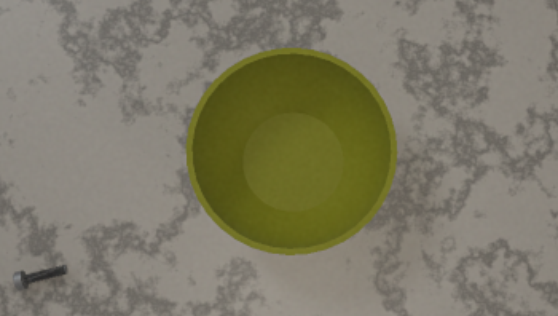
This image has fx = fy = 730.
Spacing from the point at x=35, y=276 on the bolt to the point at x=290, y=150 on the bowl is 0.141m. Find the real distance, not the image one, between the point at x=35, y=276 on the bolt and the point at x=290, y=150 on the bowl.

Using the given value, 0.141m.

